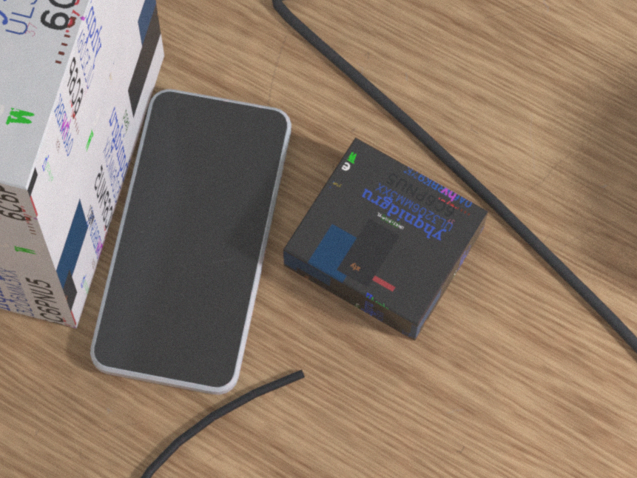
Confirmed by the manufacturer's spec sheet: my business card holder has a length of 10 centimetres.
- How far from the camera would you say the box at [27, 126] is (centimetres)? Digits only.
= 84.1
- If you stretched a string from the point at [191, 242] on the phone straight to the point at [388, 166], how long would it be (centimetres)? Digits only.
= 10.6
